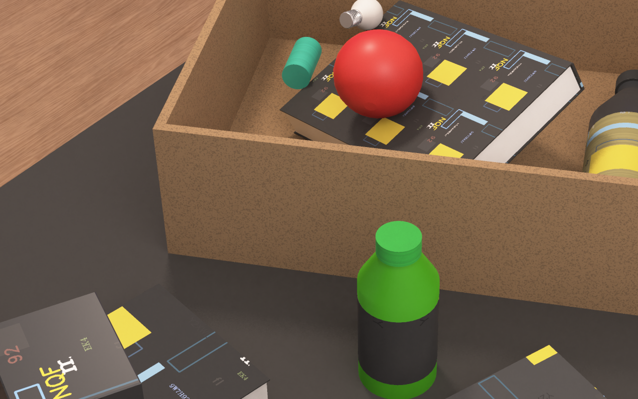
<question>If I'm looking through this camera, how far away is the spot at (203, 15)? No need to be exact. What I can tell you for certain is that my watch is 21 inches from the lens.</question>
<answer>102 inches</answer>
